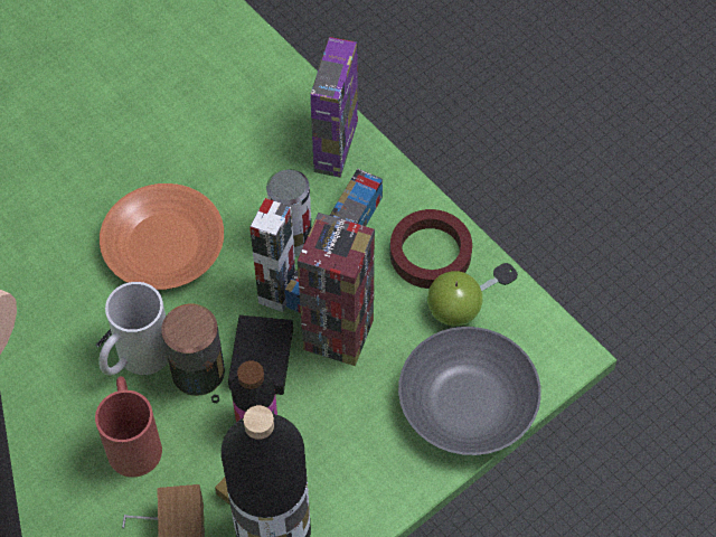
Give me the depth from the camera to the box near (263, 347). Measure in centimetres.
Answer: About 196cm
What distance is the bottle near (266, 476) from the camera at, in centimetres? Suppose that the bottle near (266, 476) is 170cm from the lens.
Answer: 170cm
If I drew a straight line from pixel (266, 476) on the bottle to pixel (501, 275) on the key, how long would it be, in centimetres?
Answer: About 55cm
